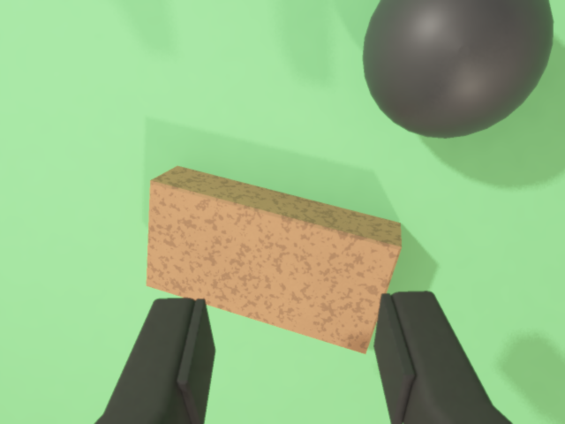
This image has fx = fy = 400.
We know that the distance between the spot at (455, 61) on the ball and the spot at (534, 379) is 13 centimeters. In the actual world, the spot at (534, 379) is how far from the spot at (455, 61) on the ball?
13 centimeters
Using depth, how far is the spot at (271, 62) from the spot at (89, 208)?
10.1 centimeters
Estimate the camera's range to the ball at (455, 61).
8.2 centimeters
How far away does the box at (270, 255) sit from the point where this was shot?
13.5 centimeters
